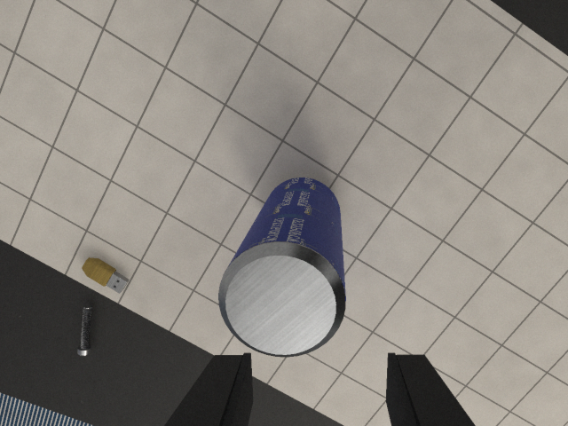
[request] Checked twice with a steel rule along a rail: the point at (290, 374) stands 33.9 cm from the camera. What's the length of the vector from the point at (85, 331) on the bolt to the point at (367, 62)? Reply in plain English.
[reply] The 3D distance between the point at (85, 331) on the bolt and the point at (367, 62) comes to 28.8 cm.
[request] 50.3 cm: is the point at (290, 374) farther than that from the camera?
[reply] No.
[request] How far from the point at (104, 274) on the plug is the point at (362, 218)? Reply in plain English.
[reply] The point at (104, 274) on the plug and the point at (362, 218) are 19.4 cm apart.
